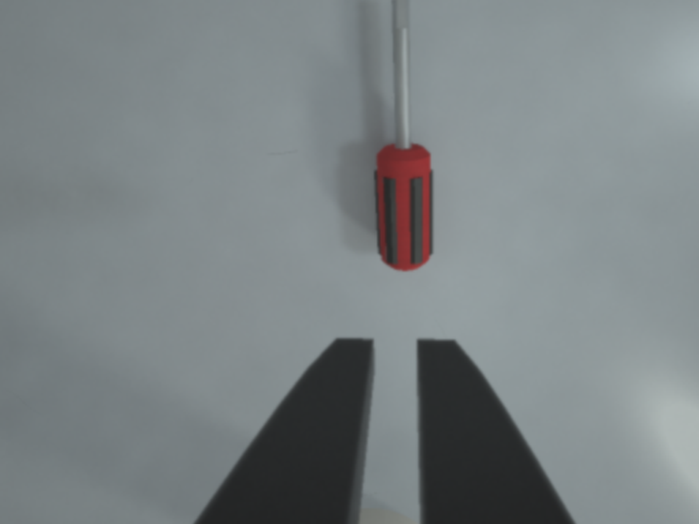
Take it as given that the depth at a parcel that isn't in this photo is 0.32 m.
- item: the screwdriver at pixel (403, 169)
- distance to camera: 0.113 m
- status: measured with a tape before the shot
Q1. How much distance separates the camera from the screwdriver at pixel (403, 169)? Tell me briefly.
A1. Depth: 0.113 m.

